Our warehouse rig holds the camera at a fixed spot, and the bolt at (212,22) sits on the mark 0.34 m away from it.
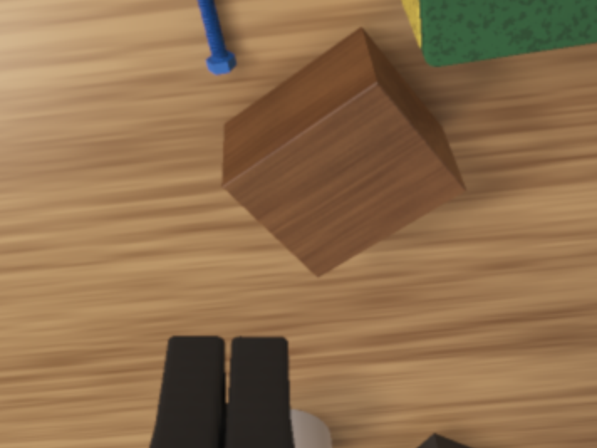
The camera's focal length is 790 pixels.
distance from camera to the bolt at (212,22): 0.34 m
